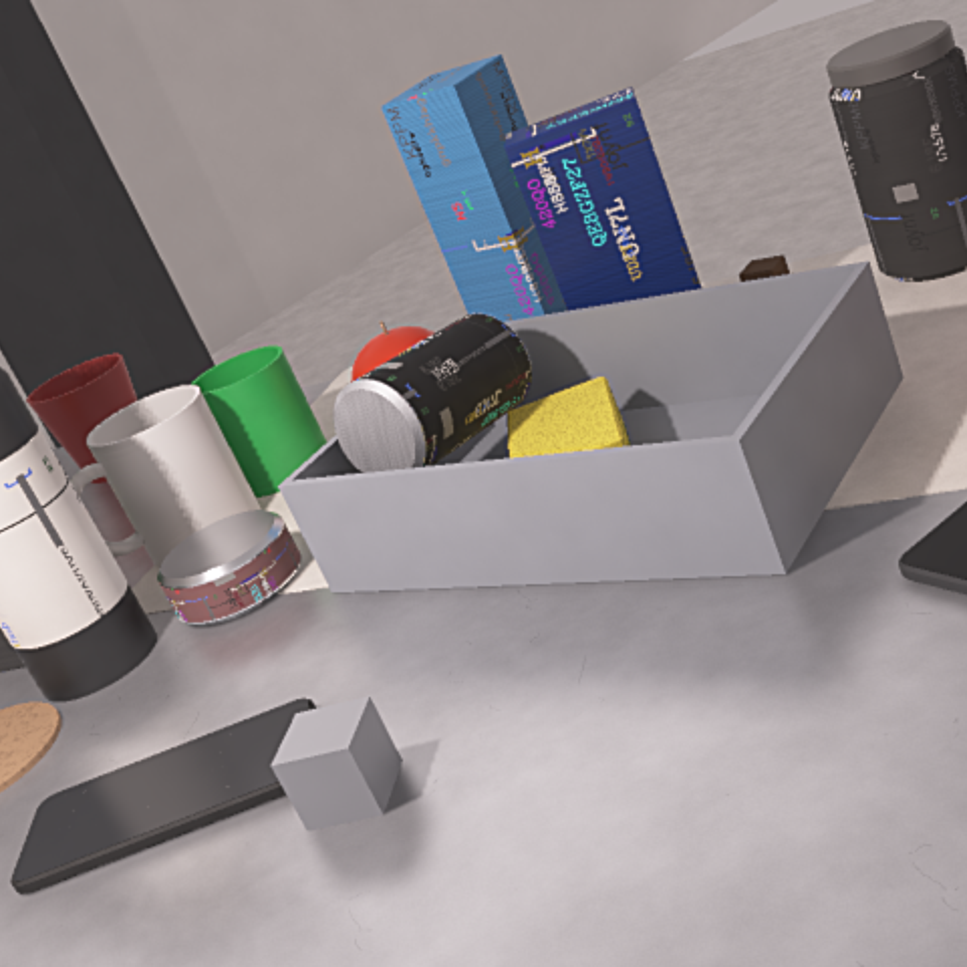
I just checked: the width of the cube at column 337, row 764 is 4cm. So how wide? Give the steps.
Real size = 4.0 cm (given)
No estimate is needed, so the answer is 4.0 cm.
